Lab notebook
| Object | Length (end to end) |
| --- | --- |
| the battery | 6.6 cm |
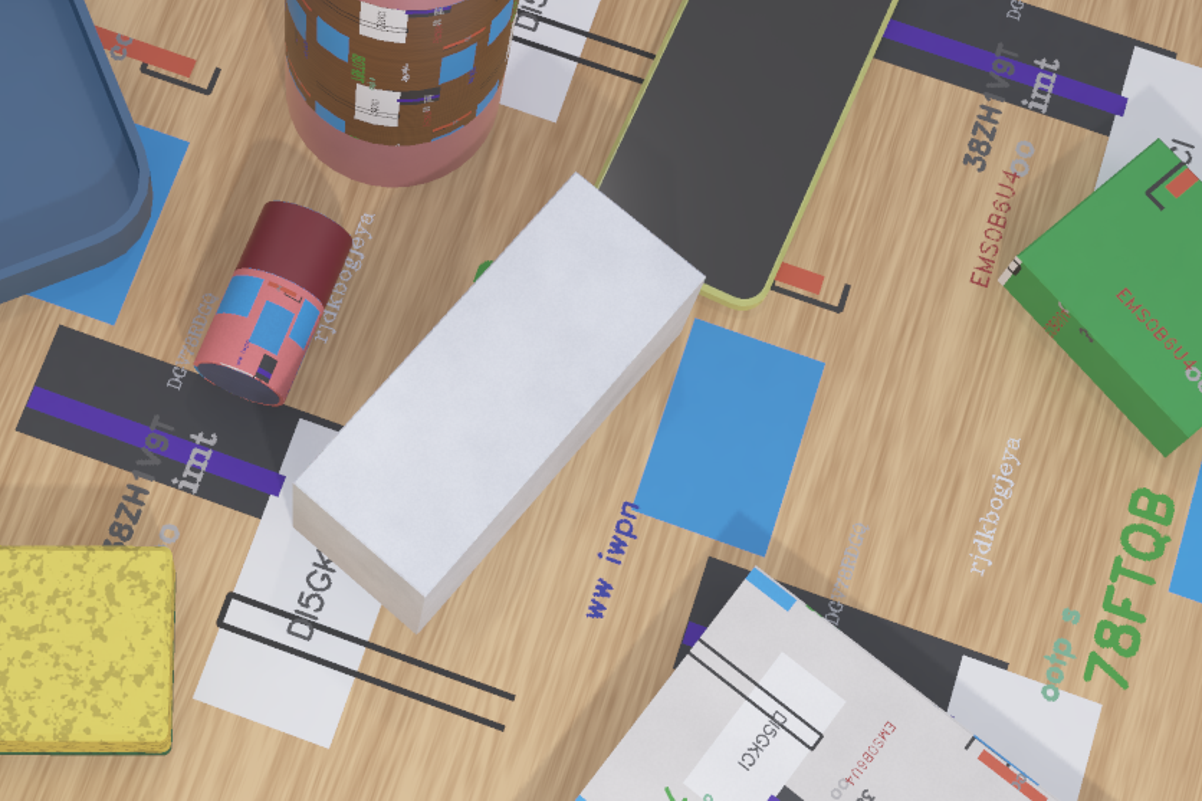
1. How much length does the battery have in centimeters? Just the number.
6.6
